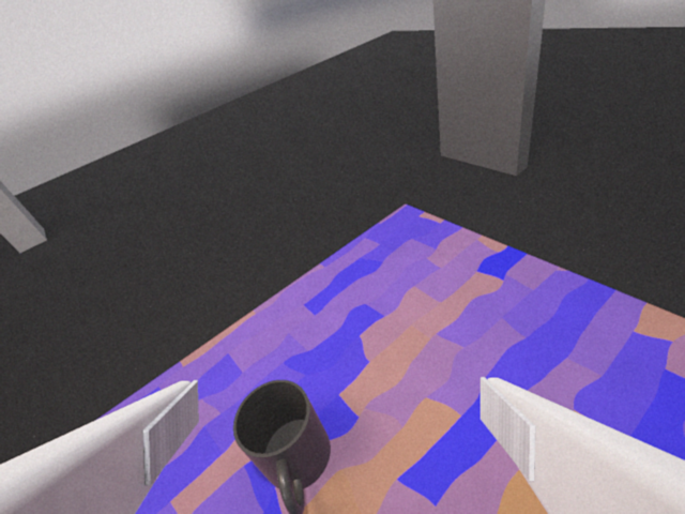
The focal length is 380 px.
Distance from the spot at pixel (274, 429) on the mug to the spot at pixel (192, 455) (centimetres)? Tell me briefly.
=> ~10.1 cm
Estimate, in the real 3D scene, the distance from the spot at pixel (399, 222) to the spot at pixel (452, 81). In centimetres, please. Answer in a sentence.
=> They're about 168.9 cm apart.
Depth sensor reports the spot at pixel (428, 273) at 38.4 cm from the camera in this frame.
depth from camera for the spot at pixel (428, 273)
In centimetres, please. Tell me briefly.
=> 38.4 cm.
